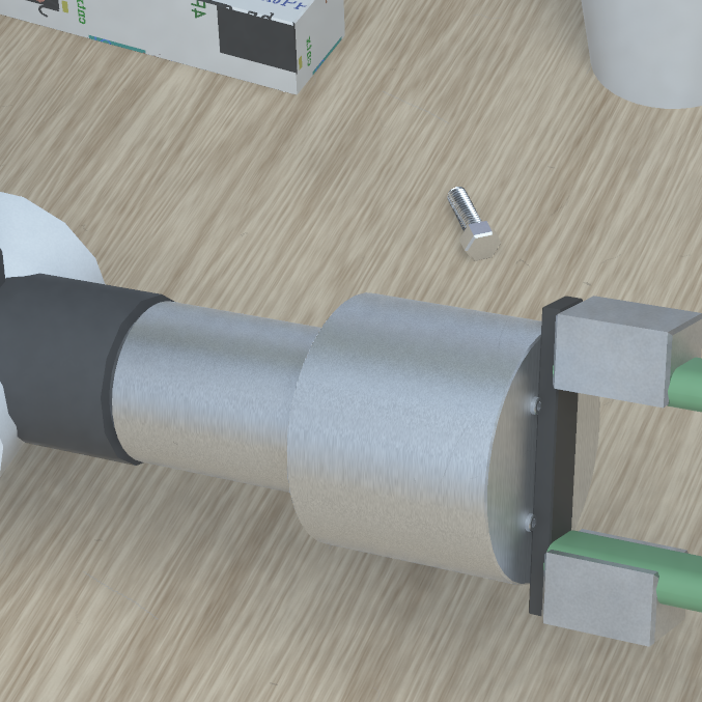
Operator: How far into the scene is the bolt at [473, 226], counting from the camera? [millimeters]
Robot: 1065 millimetres
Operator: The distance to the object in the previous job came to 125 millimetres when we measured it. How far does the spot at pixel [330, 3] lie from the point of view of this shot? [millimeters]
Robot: 1152 millimetres
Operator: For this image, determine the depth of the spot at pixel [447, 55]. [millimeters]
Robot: 1165 millimetres
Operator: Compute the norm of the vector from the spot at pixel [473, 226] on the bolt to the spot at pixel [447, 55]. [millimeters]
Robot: 125 millimetres
